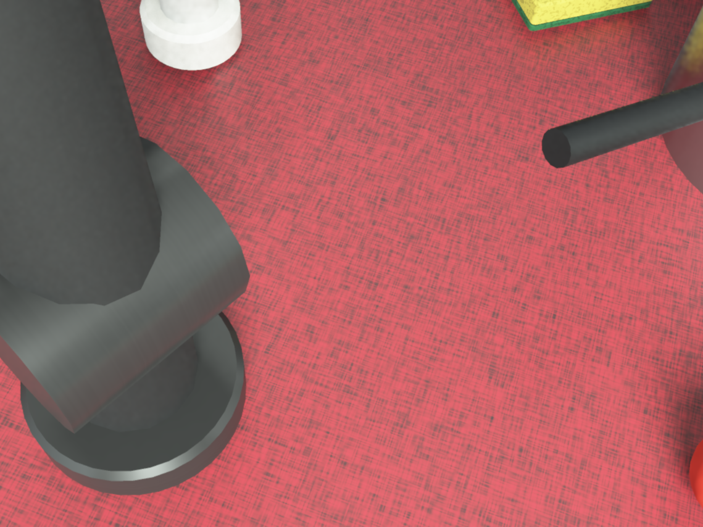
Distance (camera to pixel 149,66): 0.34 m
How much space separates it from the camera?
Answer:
The camera is 0.34 m from pixel 149,66.
